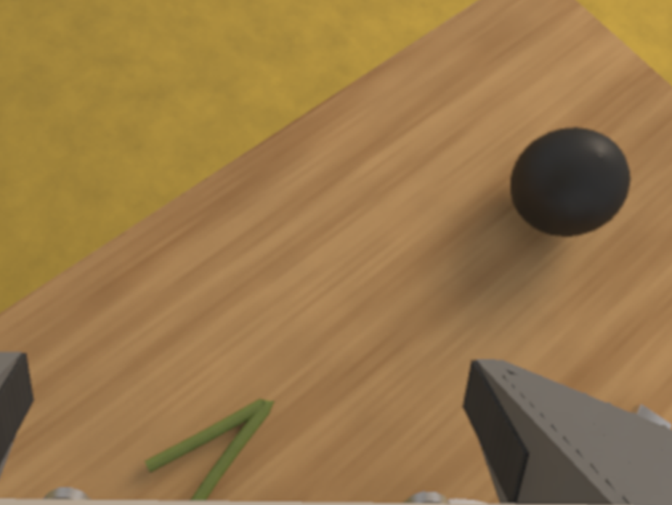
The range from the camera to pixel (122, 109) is 42 in.
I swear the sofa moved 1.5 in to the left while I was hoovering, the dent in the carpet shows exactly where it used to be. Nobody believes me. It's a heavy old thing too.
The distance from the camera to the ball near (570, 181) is 8.8 in.
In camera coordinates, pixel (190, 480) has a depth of 7.7 in.
